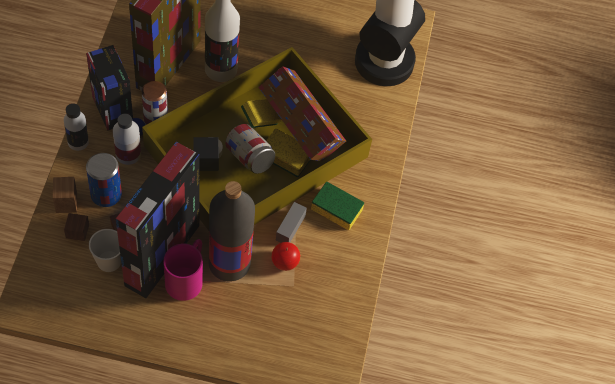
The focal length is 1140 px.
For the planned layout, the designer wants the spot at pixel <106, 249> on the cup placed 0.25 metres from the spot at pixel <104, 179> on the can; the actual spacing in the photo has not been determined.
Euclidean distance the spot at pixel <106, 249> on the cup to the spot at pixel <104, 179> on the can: 0.15 metres.
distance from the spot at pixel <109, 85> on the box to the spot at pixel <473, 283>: 1.5 metres.
